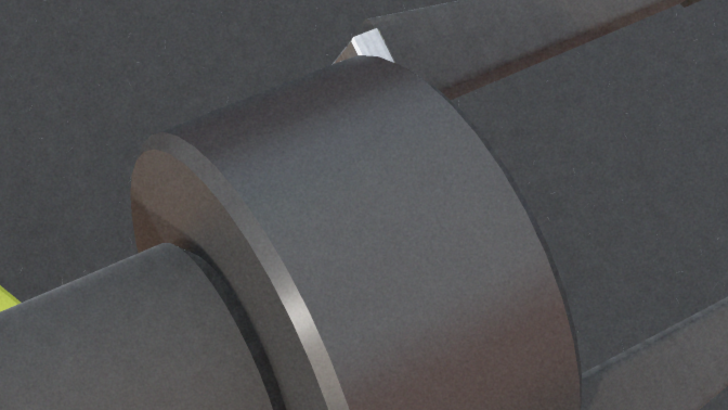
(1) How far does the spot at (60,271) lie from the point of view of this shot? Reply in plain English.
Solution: The spot at (60,271) sits about 53.9 inches away.
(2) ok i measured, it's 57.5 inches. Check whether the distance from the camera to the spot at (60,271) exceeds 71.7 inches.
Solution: No
